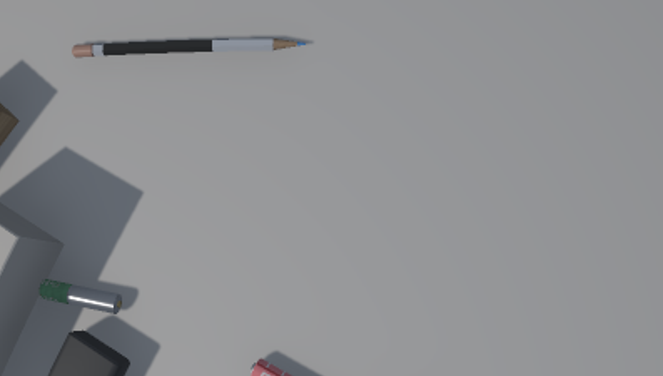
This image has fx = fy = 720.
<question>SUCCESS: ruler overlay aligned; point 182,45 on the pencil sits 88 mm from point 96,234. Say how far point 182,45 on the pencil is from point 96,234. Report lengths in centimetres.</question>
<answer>8.8 cm</answer>
